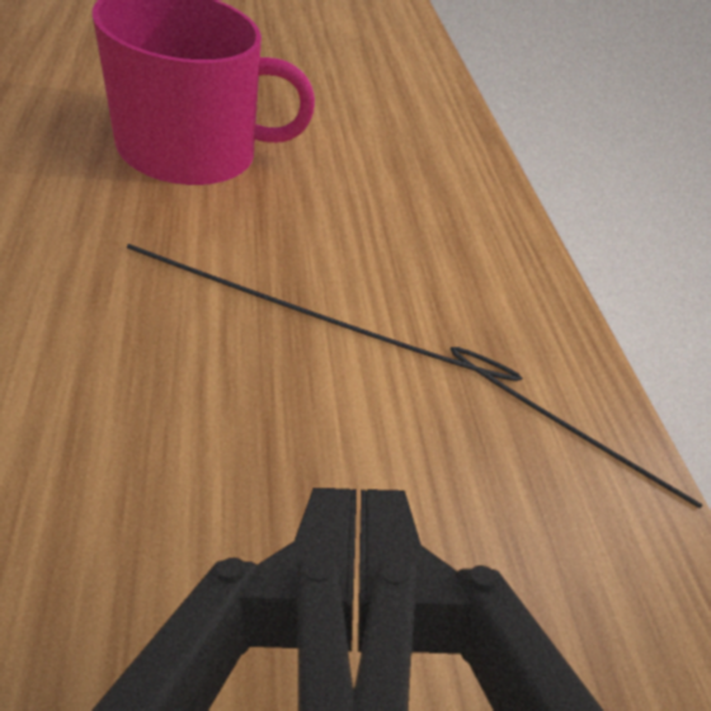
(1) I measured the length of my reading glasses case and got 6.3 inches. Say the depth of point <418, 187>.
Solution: About 14.7 inches
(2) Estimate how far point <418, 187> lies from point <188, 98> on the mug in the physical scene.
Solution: About 6.8 inches
